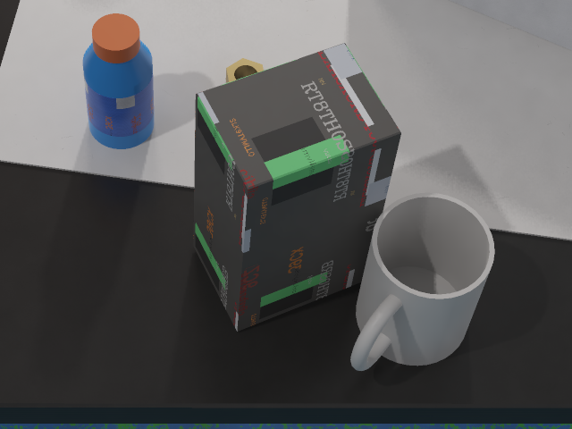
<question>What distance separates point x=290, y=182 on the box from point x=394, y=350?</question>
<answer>about 16.6 centimeters</answer>
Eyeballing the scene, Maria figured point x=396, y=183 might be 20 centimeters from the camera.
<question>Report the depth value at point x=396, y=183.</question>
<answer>about 93.1 centimeters</answer>
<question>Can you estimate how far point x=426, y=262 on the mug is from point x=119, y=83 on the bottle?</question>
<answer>about 22.9 centimeters</answer>
